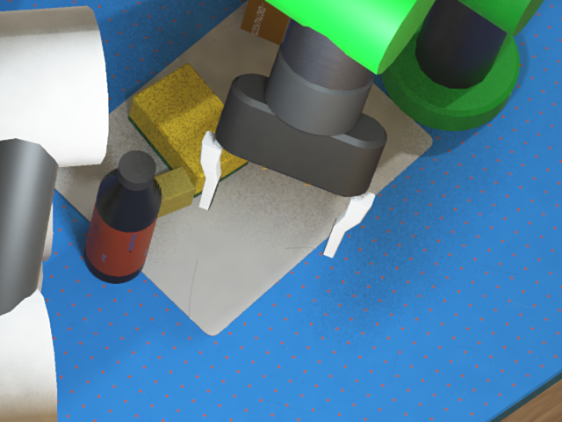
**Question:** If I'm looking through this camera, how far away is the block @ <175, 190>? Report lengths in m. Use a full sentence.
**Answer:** Measured from the camera, the block @ <175, 190> is 2.66 m away.

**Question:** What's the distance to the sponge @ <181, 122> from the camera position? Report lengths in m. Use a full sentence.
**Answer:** The range from the camera to the sponge @ <181, 122> is 2.68 m.

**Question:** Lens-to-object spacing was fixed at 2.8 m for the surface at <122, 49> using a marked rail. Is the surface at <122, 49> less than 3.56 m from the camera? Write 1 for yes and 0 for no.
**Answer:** 1

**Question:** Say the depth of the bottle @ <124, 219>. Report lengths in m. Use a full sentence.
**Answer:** The camera is separated from the bottle @ <124, 219> by 2.59 m.

